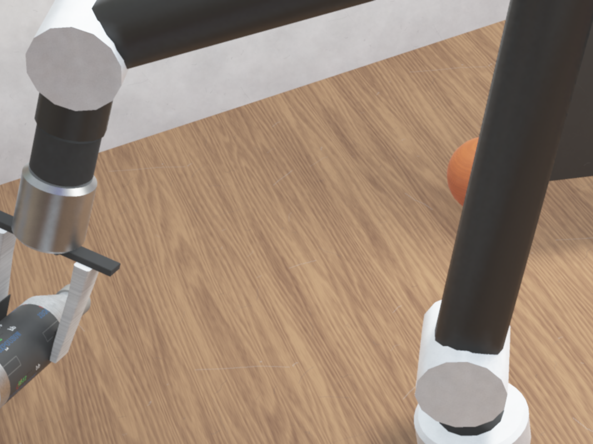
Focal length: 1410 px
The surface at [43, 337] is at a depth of 1.17 m.
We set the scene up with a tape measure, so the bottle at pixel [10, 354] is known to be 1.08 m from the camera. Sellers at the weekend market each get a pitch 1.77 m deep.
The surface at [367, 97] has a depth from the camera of 1.58 m.
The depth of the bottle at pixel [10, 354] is 1.08 m.
